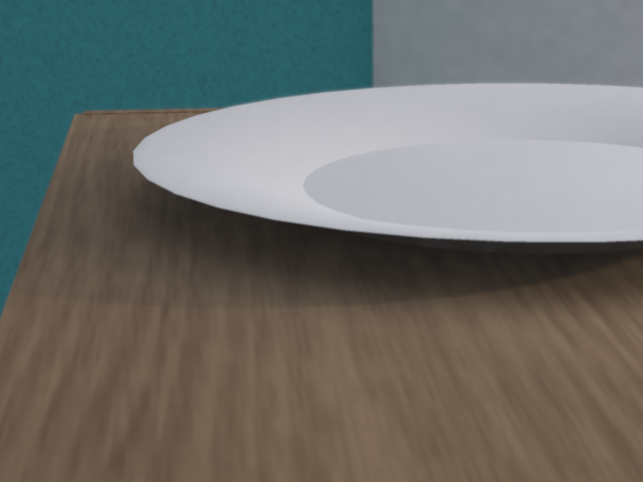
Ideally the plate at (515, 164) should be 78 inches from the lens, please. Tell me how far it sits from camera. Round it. 24 inches
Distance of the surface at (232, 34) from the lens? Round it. 166 inches
